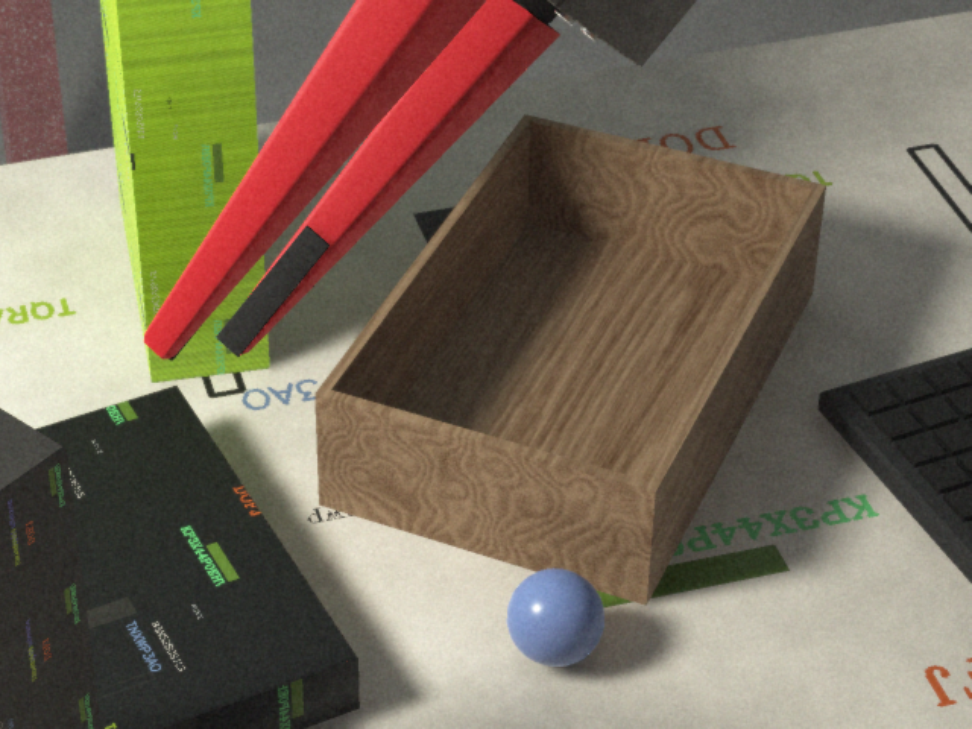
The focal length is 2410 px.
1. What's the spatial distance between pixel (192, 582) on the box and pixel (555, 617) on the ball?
14.9 cm.
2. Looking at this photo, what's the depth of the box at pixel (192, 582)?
98.9 cm.
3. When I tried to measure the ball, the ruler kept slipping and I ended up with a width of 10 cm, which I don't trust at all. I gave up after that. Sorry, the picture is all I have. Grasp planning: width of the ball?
3.8 cm.
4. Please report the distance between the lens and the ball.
96.3 cm.
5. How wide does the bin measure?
17.2 cm.
